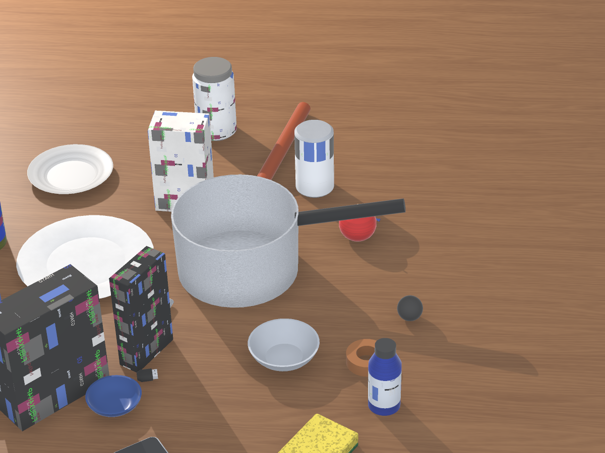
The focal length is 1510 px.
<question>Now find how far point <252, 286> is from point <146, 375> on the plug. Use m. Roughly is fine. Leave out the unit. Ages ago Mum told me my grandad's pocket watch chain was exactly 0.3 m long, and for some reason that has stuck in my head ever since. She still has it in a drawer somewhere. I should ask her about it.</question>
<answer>0.2</answer>
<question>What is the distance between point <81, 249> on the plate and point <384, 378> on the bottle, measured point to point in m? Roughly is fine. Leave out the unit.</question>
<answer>0.6</answer>
